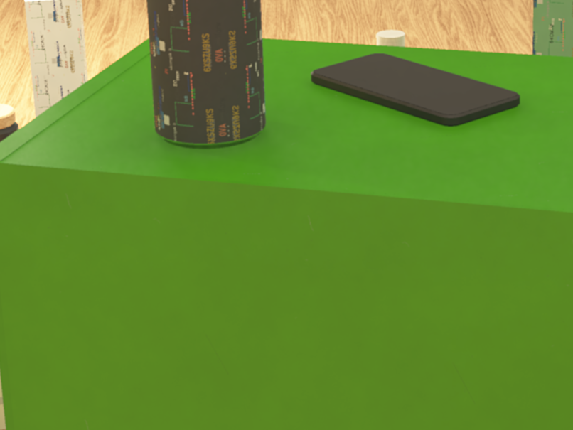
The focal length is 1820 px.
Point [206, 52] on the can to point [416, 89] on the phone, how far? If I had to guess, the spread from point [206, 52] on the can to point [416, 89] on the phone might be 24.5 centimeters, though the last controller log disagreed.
Approximately 17.7 centimeters
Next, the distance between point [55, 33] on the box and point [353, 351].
Approximately 114.2 centimeters
